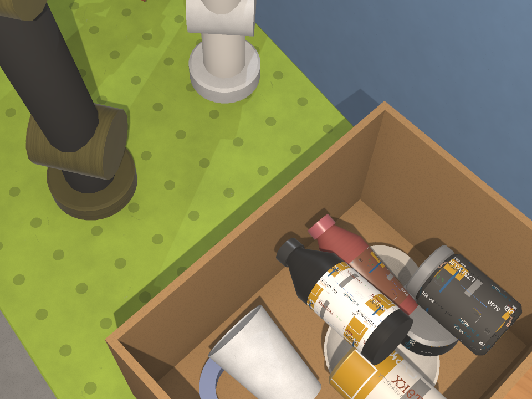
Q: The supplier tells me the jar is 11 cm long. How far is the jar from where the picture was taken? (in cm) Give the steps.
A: True size = 11.0 cm (as stated)
Edges: (422, 263), (503, 334)
Apparent size = √((503 - 422)² + (334 - 263)²) = 108 px
Focal length ≈ 790 px
Distance = focal length · true size / apparent size = 790 · 11.0 / 108 = 80.5 cm
